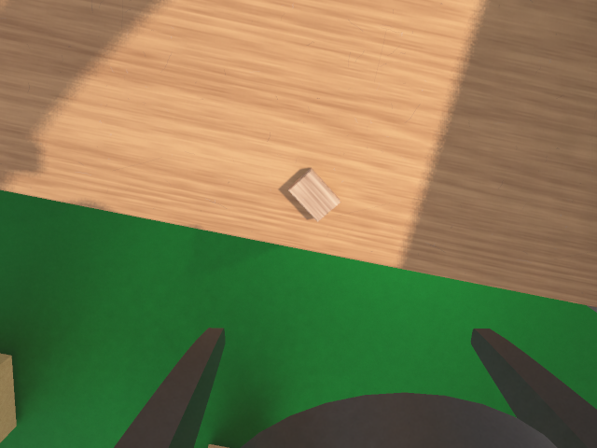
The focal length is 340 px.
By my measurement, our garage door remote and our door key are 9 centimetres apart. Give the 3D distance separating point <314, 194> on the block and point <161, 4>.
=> 22 centimetres
